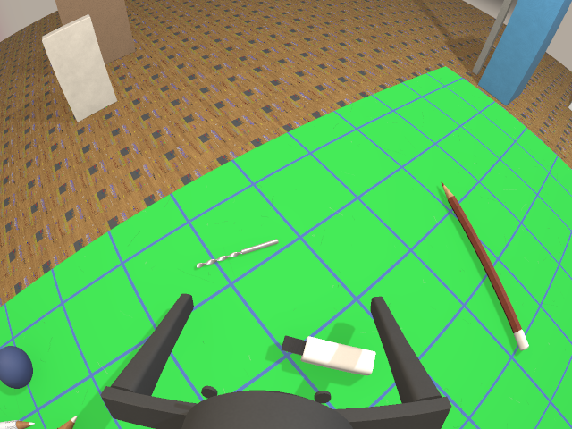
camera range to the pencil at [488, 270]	188 mm
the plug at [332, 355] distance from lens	151 mm
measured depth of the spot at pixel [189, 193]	220 mm
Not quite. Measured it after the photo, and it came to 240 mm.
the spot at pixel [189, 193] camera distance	240 mm
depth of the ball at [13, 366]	132 mm
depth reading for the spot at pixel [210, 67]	1725 mm
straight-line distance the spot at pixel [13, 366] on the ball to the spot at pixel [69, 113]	1914 mm
